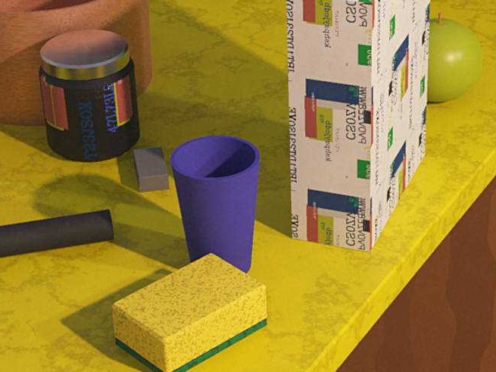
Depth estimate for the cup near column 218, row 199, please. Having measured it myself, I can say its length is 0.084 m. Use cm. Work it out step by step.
True size ≈ 8.4 cm (given)
Edge pixels: (207, 254), (216, 136)
Size in pixels = sqrt((216 - 207)^2 + (254 - 136)^2) = 118 px
Focal length ≈ 1380 px
Depth = focal length * true size / size in pixels = 1380 * 8.4 / 118 = 98.2 cm
